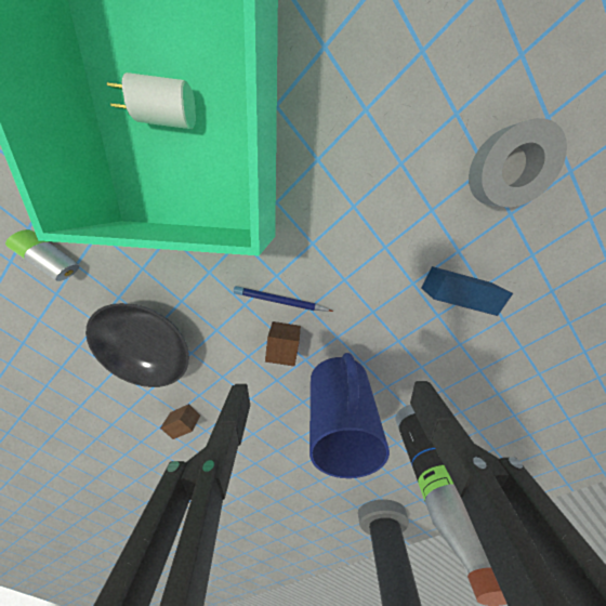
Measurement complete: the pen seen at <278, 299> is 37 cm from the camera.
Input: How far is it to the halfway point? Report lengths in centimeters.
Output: Going by the figure you gave, it's 18.5 cm.
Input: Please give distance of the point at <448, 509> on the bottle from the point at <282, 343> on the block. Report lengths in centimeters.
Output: I get 31.3 cm.
